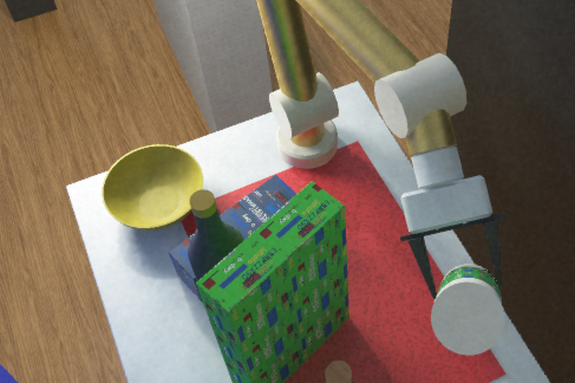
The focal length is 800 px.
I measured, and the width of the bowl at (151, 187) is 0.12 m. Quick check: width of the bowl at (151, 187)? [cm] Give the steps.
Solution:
Actual size ≈ 12.0 cm (your figure)
There's nothing to calculate: the width is 12.0 cm.
